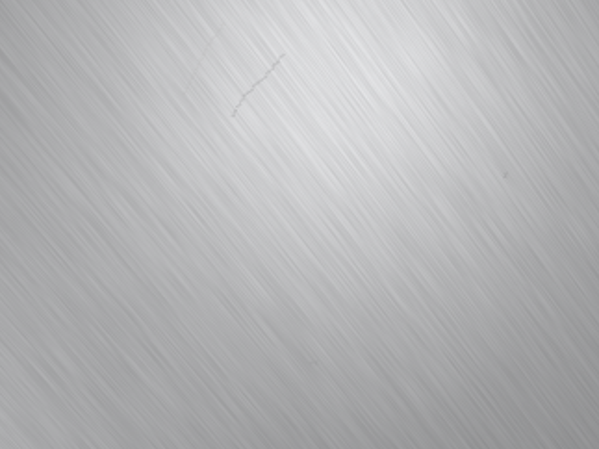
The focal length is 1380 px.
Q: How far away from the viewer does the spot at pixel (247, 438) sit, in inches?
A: roughly 11.4 inches
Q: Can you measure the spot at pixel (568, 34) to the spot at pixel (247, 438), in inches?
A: roughly 4.2 inches
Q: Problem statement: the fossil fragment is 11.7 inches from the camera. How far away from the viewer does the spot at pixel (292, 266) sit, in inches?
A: roughly 10.9 inches
